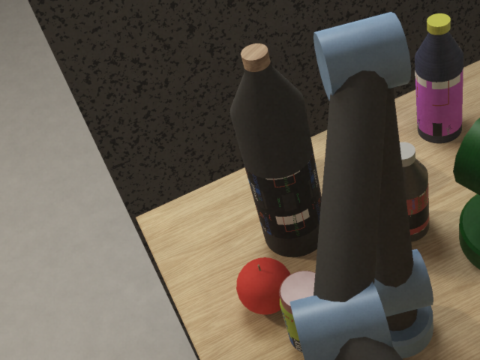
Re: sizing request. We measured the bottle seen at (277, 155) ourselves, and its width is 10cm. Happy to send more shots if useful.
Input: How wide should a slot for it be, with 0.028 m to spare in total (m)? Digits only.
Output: 0.128
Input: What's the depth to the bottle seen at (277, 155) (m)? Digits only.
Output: 1.009
